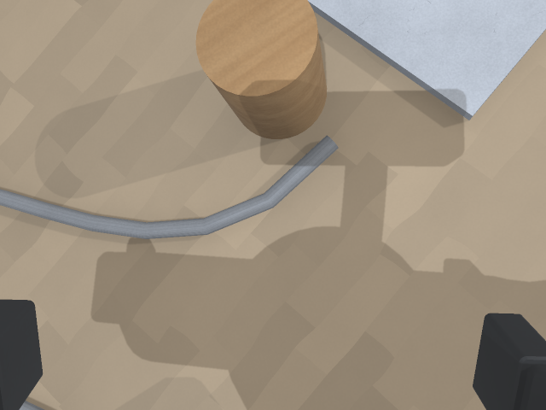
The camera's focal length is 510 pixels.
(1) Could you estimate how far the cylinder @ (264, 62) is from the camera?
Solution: Roughly 156 mm from the viewpoint.
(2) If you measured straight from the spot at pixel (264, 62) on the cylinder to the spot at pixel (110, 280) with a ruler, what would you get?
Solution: ~109 mm
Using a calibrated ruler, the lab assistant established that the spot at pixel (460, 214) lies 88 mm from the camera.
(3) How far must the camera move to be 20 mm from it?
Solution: It works out to 68 mm.
